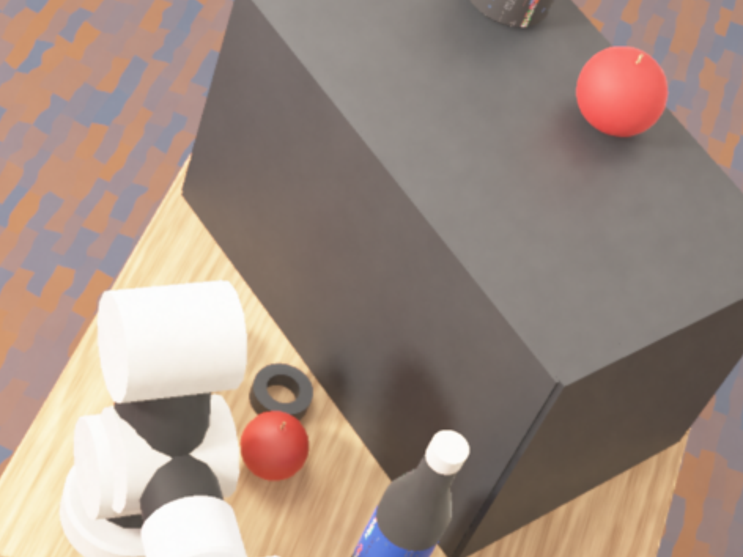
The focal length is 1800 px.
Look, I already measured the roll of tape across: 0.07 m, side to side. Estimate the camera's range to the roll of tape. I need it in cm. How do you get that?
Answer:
Real span = 7.0 cm, as given
Edges: (251, 387), (312, 394)
Span in the image = √((312 − 251)² + (394 − 387)²) = 61 px
Depth = focal length × real span ÷ span in the image = 1800 × 7.0 ÷ 61 = 206.6 cm
